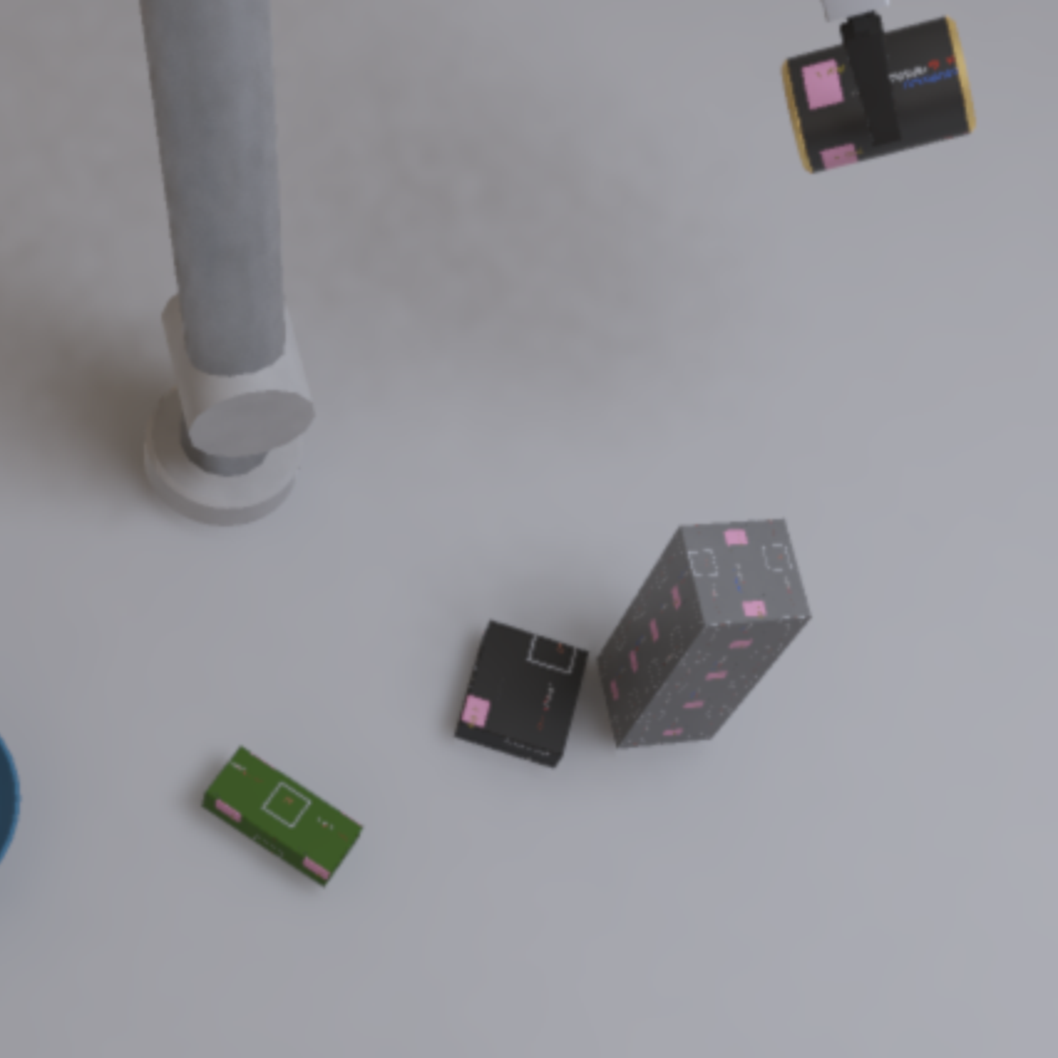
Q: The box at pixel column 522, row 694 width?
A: Roughly 0.08 m.
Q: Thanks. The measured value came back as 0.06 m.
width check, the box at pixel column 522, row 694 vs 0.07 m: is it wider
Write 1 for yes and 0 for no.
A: 0
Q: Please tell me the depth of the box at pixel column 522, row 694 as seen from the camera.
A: 1.05 m.
